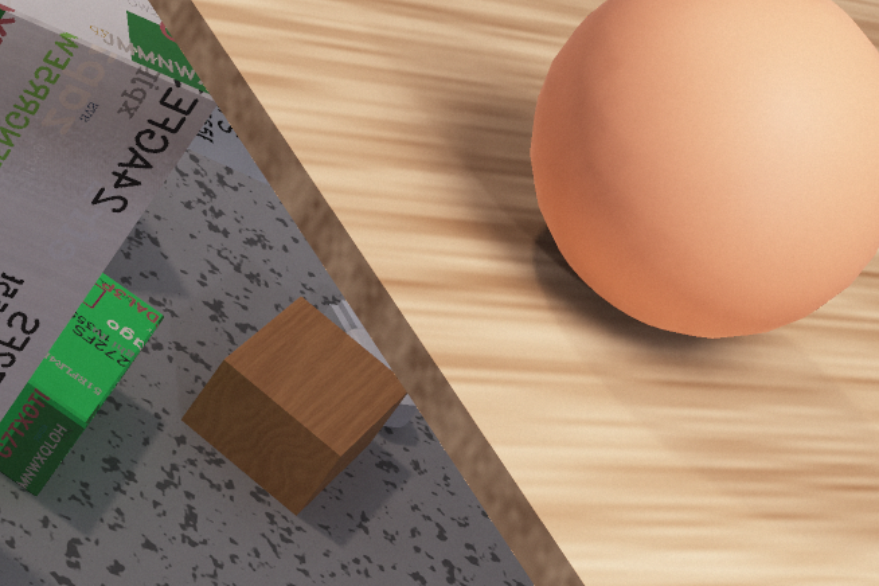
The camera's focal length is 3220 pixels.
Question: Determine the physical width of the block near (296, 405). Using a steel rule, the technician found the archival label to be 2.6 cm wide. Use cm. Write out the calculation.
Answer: Depth ≈ 96.0 cm
Edges: (234, 351), (358, 455)
Size in the image = √((358 − 234)² + (455 − 351)²) = 162 px
Real size = depth × size in the image / focal length = 96.0 × 162 / 3220 = 4.8 cm
